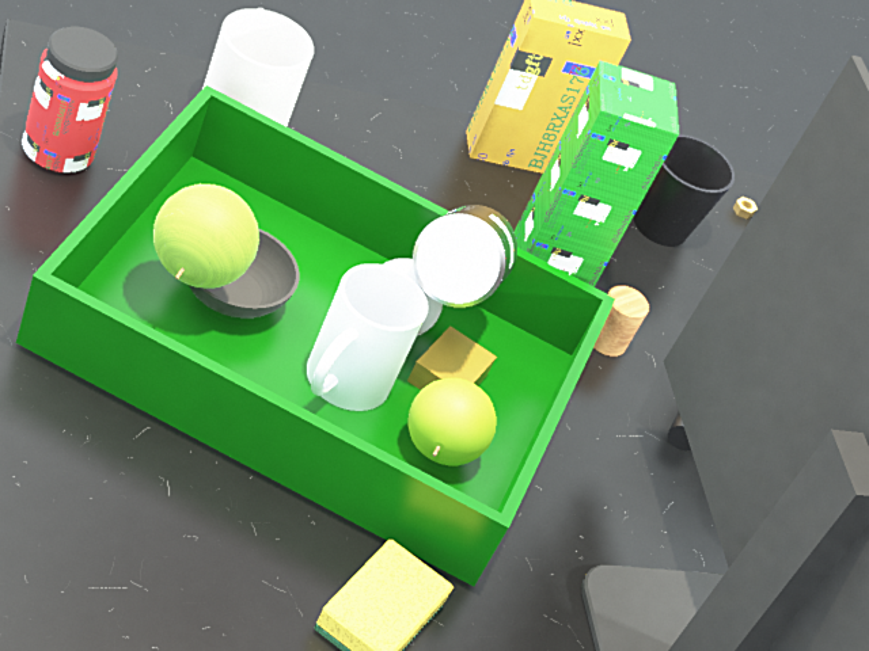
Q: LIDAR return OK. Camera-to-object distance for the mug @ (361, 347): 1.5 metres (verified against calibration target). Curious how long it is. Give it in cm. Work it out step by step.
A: Depth = 150.0 cm (from the question)
Edge pixels: (335, 405), (396, 270)
Apparent size = √((396 − 335)² + (405 − 270)²) = 148 px
Focal length ≈ 1820 px
True size = depth × apparent size / focal length = 150.0 × 148 / 1820 = 12.2 cm
